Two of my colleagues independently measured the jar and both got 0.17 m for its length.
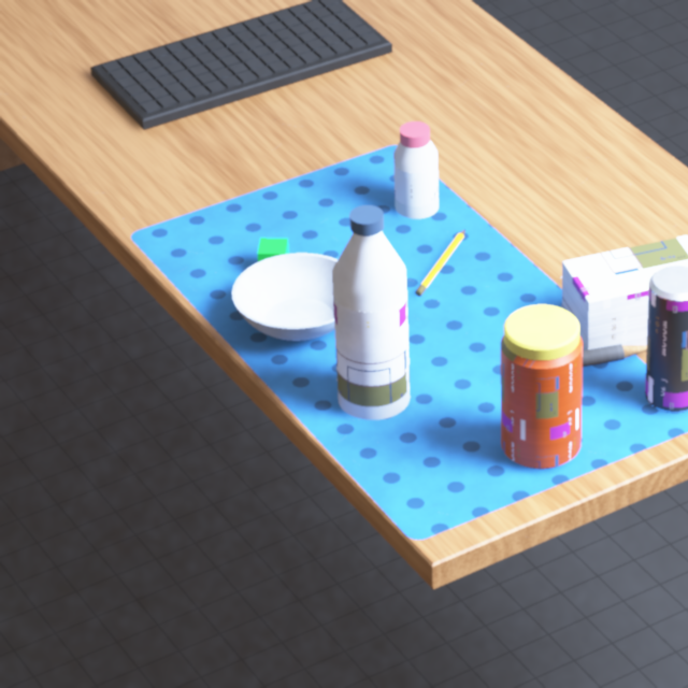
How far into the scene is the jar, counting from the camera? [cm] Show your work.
True size: about 17.0 cm (from the question)
Edges: (541, 305), (541, 468)
Apparent size = 468 - 305 = 163 px
Focal length: about 2880 px
Distance = focal length * true size / apparent size = 2880 * 17.0 / 163 = 300.4 cm
